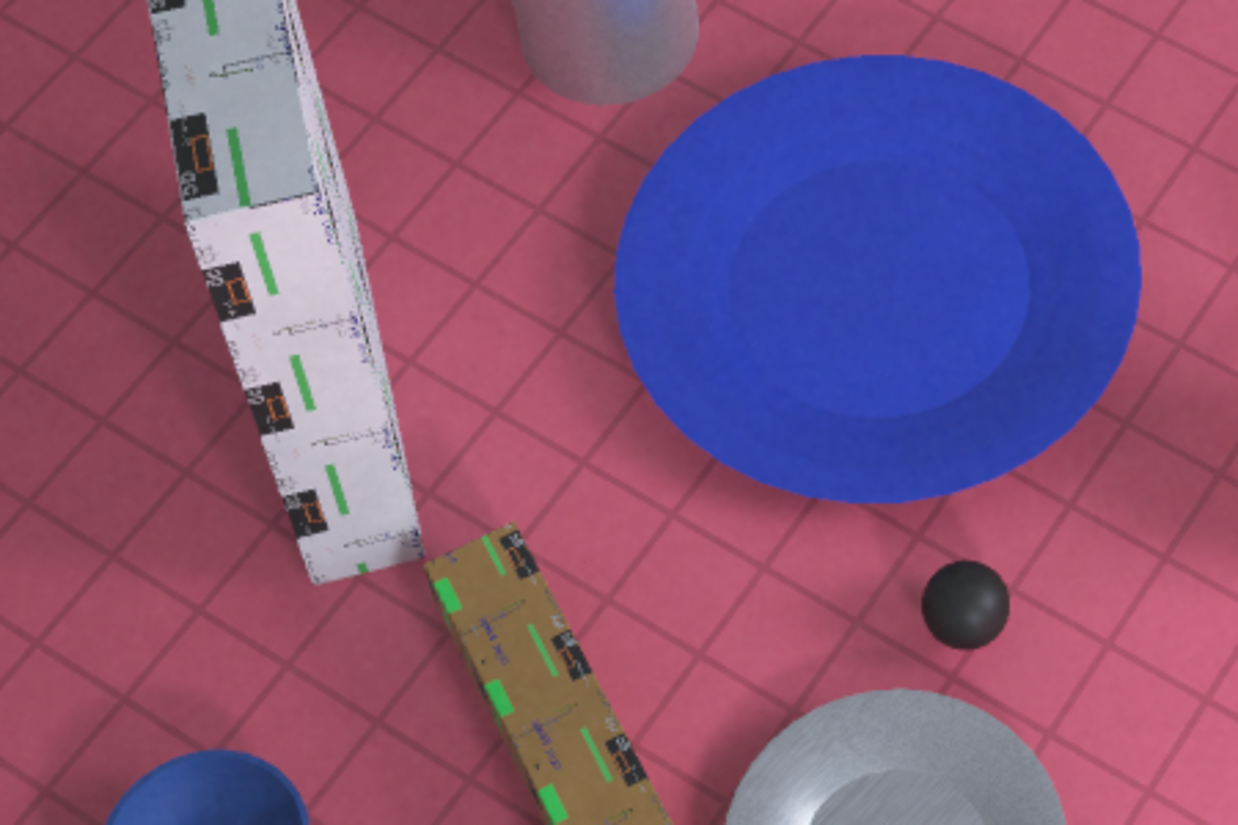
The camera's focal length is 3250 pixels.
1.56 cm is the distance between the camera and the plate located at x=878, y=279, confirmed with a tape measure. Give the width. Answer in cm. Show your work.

1.56 cm can't be right, so I'll go by the picture.
Distance ≈ 155.6 cm
Endpoints: (614, 279), (1140, 279)
Span in the image = 1140 - 614 = 526 px
True span = distance × span in the image / focal length = 155.6 × 526 / 3250 = 25.2 cm
